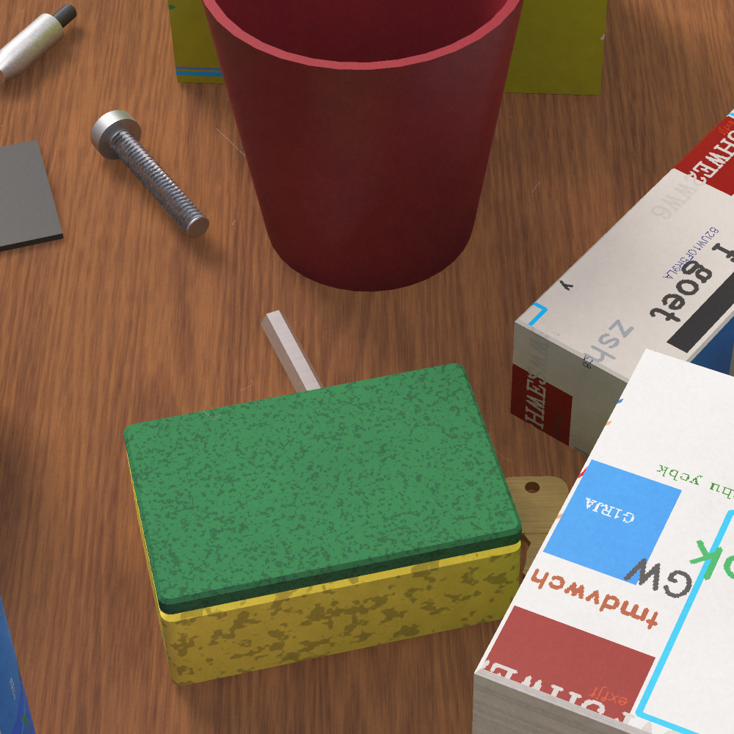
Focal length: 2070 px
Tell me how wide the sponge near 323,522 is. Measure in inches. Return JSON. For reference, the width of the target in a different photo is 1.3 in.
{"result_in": 3.6}
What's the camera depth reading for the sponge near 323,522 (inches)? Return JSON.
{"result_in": 20}
